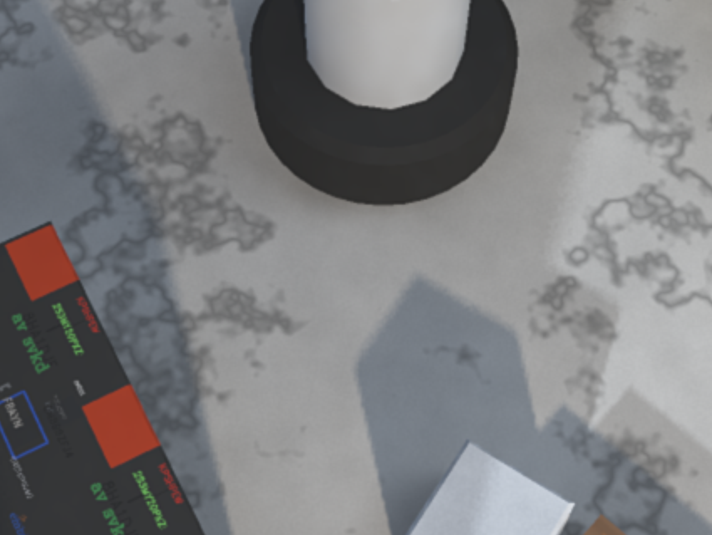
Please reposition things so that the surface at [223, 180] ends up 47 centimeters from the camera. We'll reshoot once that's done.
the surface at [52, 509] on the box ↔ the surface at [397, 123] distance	16.7 centimeters.
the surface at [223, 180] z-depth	50.8 centimeters.
